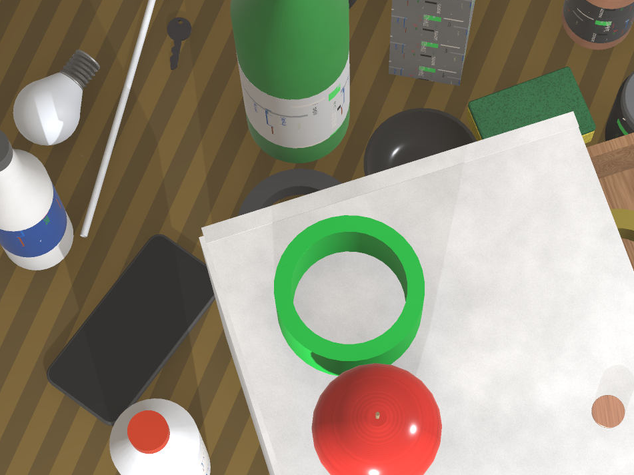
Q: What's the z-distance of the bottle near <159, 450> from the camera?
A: About 143 centimeters.
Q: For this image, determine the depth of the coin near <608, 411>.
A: I'd estimate 129 centimeters.
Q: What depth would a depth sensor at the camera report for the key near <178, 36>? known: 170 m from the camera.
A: I think there's been a mix-up: it looks like 169 centimeters, not 170 m.
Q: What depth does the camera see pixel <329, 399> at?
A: Looks like 124 centimeters.
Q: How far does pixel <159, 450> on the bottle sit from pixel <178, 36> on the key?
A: It's about 42 centimeters.
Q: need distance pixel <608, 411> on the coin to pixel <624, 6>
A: It's about 43 centimeters.
